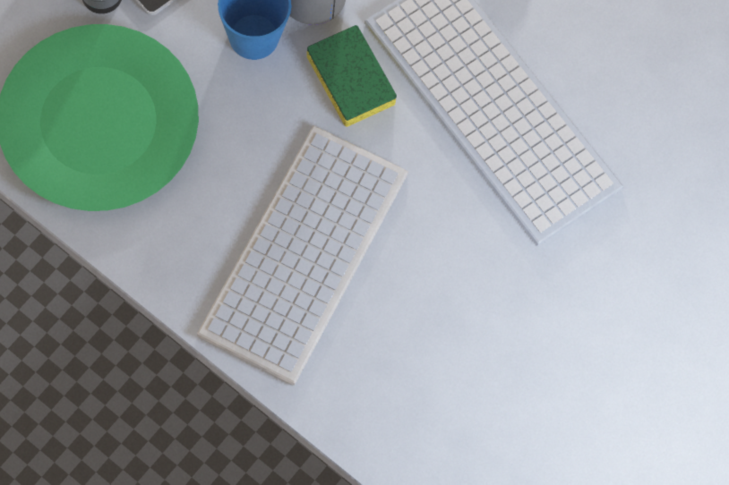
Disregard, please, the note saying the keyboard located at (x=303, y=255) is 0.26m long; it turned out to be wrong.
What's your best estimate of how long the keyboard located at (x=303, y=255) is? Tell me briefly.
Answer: The true length of the keyboard located at (x=303, y=255), not its pixel size, is 0.3m.
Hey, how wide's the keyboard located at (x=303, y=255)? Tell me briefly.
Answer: Width-wise, the keyboard located at (x=303, y=255) comes in at 0.13m.
